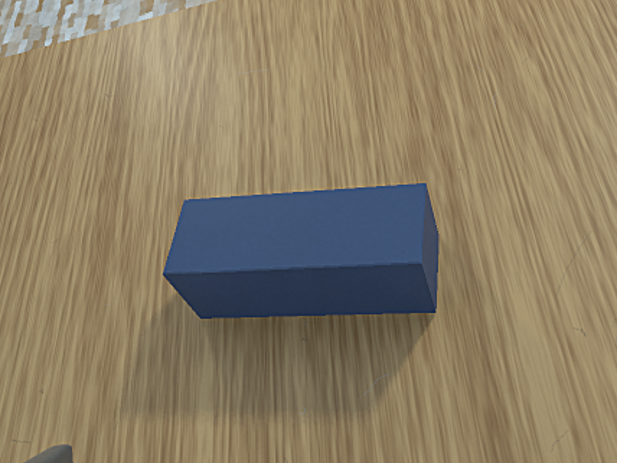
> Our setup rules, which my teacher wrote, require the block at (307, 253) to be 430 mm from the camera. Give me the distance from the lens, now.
323 mm
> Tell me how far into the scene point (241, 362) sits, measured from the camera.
354 mm
